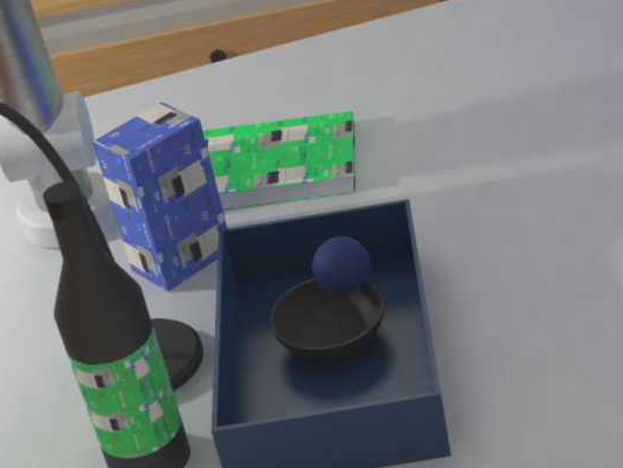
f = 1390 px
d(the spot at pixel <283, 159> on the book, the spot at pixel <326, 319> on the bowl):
0.29 m.
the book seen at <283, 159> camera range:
1.64 m.
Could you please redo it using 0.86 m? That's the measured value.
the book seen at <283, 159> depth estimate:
0.86 m.
